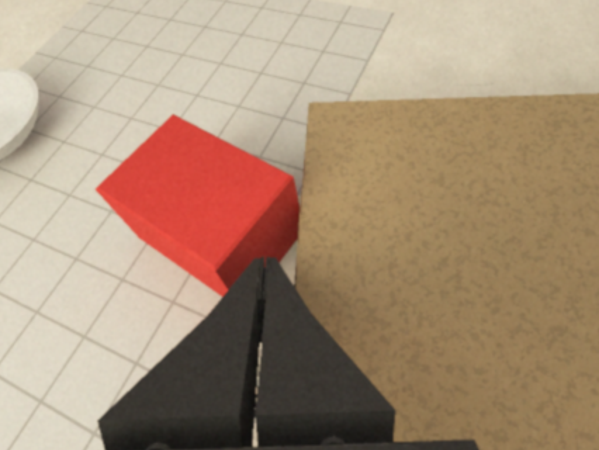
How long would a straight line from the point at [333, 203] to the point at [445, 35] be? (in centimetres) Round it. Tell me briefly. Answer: Straight line: 16 centimetres.
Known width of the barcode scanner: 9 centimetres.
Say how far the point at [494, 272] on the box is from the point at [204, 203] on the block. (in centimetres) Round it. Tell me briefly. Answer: Estimated: 11 centimetres.
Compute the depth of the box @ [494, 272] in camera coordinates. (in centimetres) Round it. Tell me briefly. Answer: Approximately 16 centimetres.
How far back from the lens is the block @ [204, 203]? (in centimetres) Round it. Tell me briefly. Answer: Depth: 17 centimetres.
